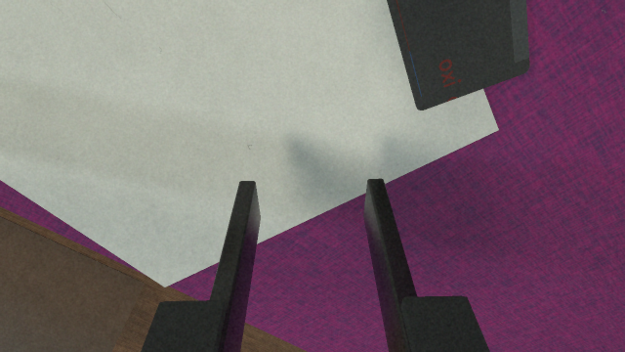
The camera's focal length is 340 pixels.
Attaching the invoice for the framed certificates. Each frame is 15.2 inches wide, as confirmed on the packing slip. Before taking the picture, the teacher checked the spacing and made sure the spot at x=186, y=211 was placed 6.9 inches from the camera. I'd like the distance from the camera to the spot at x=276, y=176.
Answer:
Depth: 6.3 inches.
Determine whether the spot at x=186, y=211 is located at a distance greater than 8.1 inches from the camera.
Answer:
Nope
